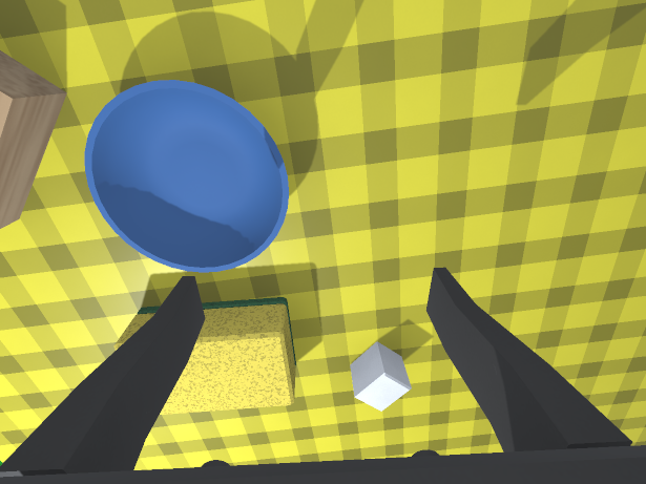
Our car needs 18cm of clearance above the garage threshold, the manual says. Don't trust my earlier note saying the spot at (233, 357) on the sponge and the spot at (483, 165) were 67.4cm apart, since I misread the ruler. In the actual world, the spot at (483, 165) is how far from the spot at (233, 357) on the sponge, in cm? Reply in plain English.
I'd say 17.4cm.
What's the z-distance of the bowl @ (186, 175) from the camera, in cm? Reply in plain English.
Roughly 17.2cm from the viewpoint.
